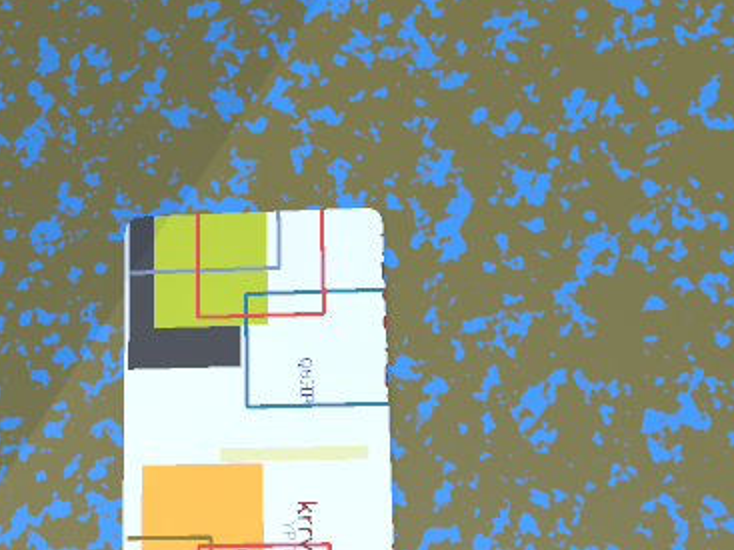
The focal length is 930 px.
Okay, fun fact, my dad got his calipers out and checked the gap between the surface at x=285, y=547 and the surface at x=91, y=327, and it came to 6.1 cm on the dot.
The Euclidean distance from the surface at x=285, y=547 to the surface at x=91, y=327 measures 6.1 cm.
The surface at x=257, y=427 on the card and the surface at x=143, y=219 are 5.1 cm apart.
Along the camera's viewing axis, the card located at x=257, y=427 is 18.7 cm out.
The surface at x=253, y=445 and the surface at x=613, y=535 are 7.3 cm apart.
